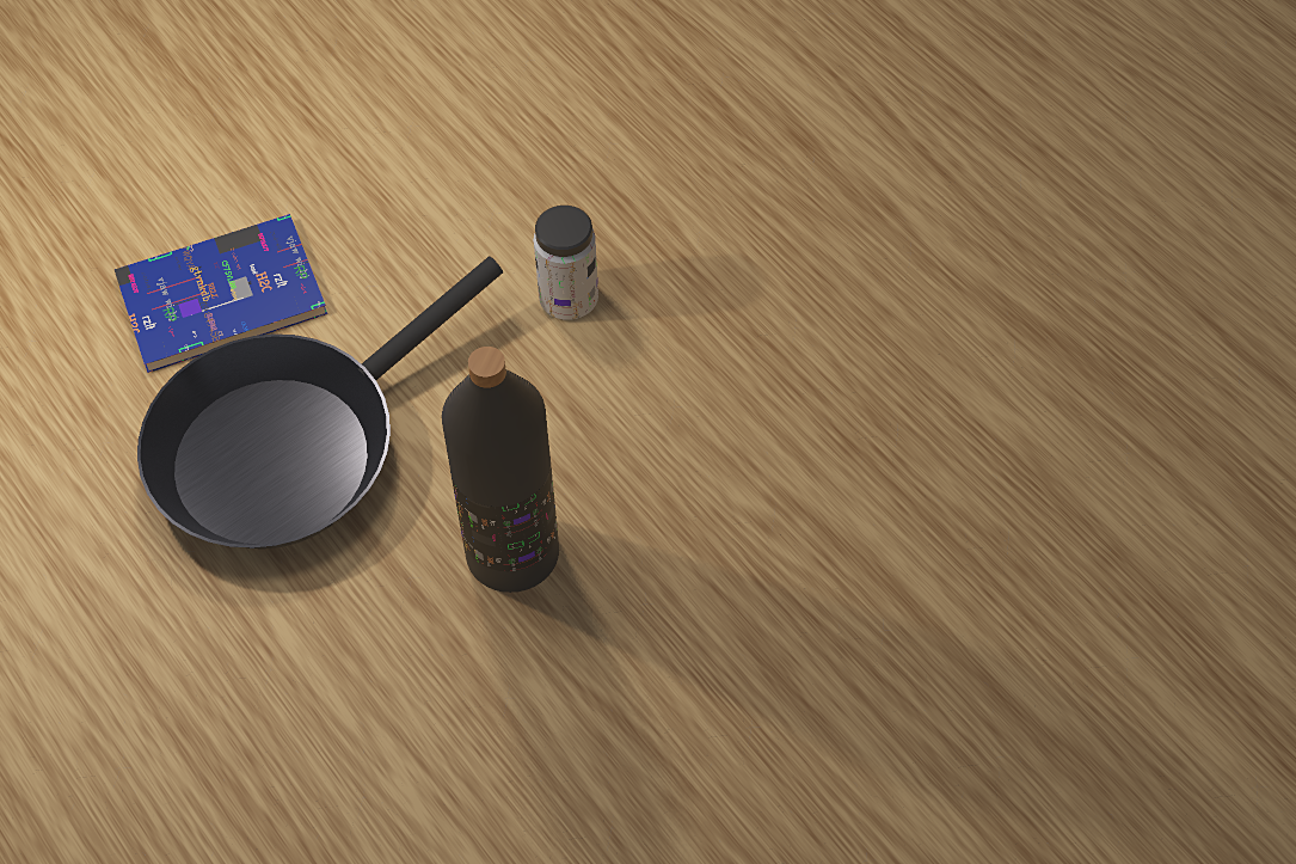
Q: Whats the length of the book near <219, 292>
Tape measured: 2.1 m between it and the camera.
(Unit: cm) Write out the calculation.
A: Distance from the camera ≈ 210.0 cm (your figure)
Edge pixels: (130, 321), (308, 263)
Size in pixels = sqrt((308 - 130)^2 + (321 - 263)^2) = 187 px
Focal length ≈ 2030 px
Actual size = distance from the camera * size in pixels / focal length = 210.0 * 187 / 2030 = 19.3 cm
